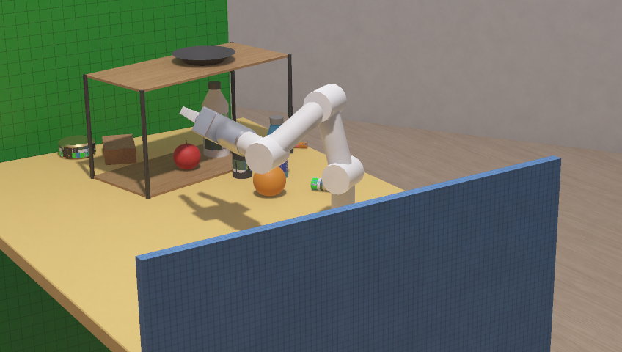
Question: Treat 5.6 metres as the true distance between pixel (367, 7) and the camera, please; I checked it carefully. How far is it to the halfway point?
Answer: Going by the figure you gave, it's 2.8 metres.

